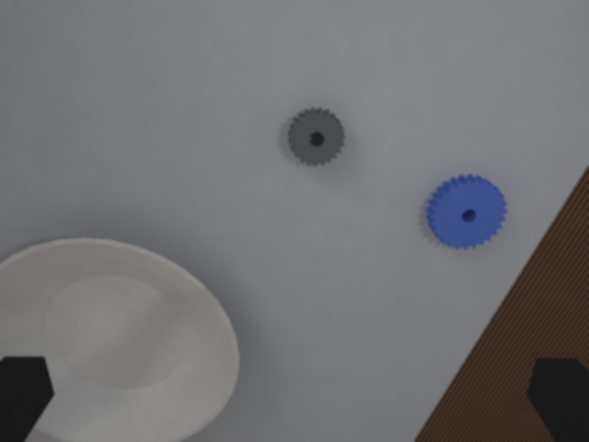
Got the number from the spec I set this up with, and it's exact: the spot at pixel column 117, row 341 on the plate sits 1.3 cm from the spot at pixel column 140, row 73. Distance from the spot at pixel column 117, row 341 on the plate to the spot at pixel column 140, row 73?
I think there's been a mix-up: it looks like 17.2 cm, not 1.3 cm.
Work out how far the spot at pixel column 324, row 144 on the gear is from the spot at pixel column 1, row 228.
19.7 cm or so.
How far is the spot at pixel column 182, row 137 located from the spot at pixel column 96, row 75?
I get 5.3 cm.
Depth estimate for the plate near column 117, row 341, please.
It's 29.9 cm away.
